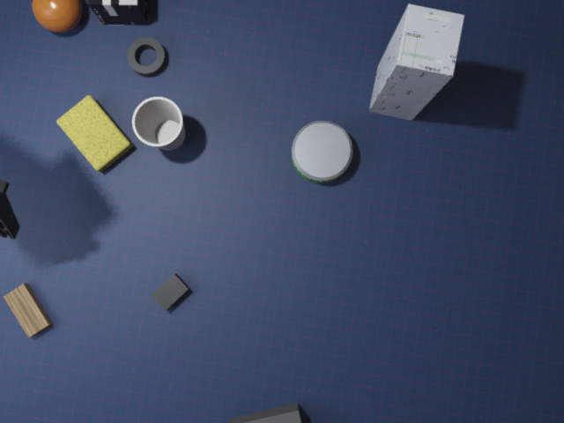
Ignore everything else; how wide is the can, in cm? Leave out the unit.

8.3

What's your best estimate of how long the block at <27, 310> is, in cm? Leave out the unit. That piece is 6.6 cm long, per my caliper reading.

6.6

